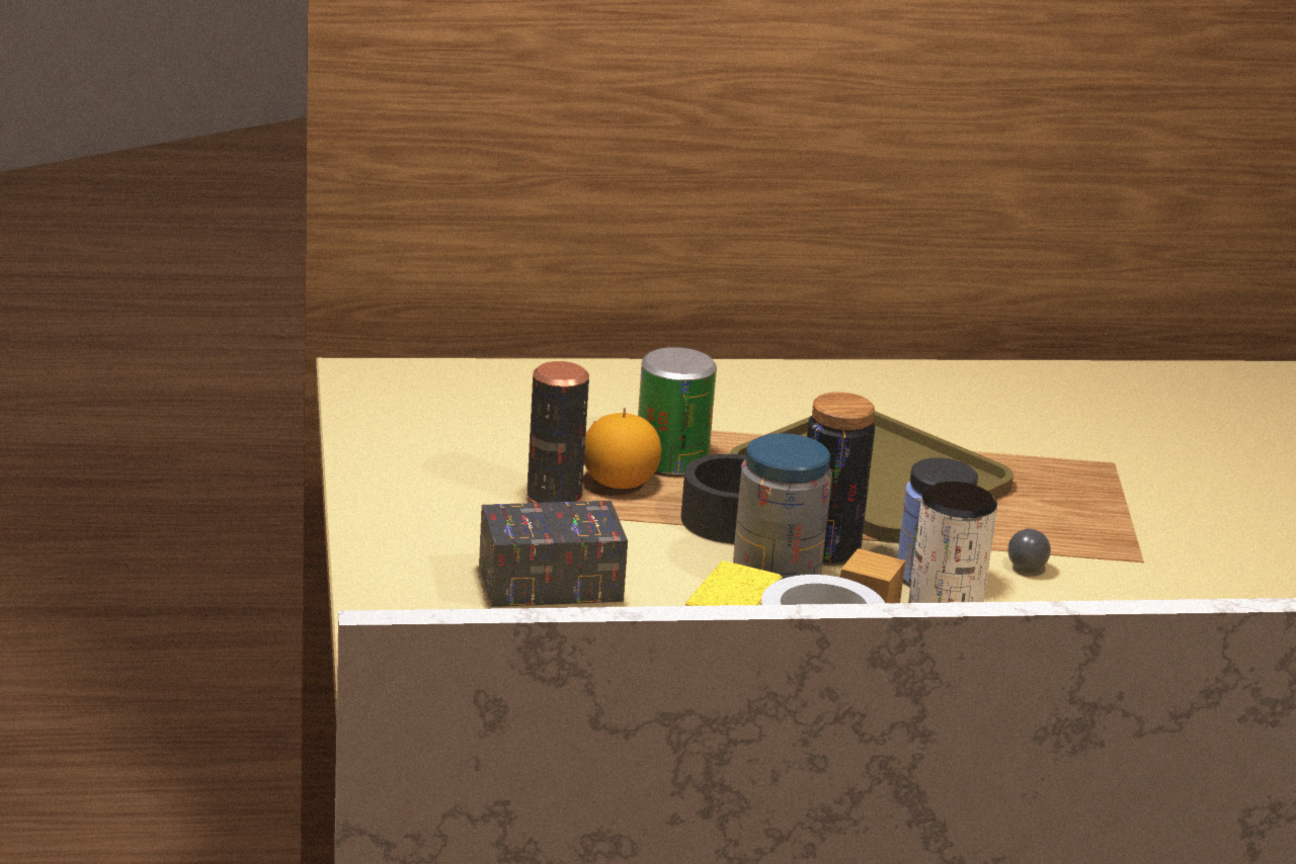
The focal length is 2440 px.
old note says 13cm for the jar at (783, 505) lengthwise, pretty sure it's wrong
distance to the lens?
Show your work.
Actual size ≈ 12.6 cm
Edges: (775, 573), (790, 434)
Size in pixels = √((790 - 775)² + (573 - 434)²) = 140 px
Depth = focal length × actual size / size in pixels = 2440 × 12.6 / 140 = 219.6 cm
